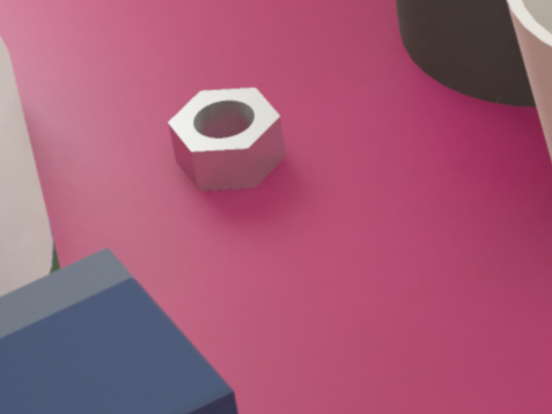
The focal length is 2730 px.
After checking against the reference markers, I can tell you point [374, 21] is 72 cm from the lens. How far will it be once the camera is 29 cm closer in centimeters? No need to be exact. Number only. 43
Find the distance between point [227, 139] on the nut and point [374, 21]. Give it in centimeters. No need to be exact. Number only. 7
